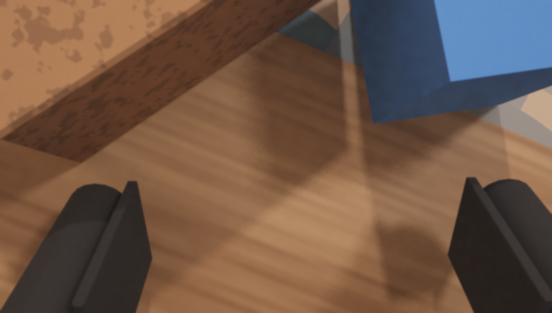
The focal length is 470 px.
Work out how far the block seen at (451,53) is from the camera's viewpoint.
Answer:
0.081 meters
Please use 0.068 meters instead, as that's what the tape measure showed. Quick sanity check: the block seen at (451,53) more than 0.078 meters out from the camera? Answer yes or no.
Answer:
no
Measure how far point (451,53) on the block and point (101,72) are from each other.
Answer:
0.049 meters
